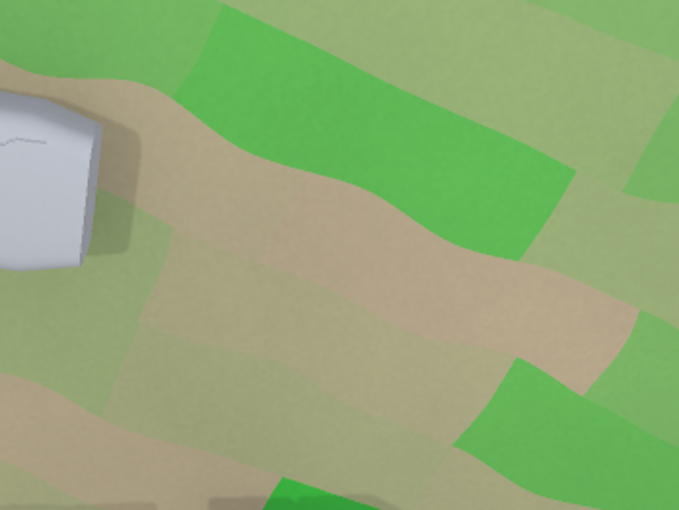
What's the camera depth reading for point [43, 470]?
around 0.13 meters
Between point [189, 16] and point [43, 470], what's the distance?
around 0.058 meters
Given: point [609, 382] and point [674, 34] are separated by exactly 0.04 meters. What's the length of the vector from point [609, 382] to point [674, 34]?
0.04 meters
